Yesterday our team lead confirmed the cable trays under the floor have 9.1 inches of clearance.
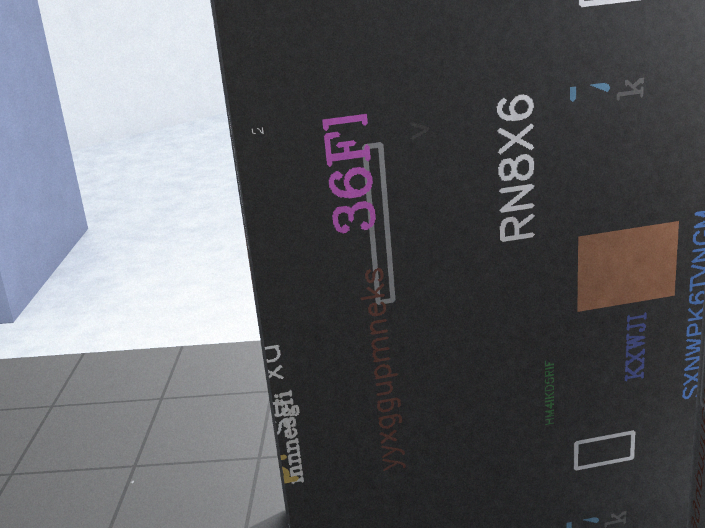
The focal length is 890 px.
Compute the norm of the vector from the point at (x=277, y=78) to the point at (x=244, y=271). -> Close to 78.3 inches.
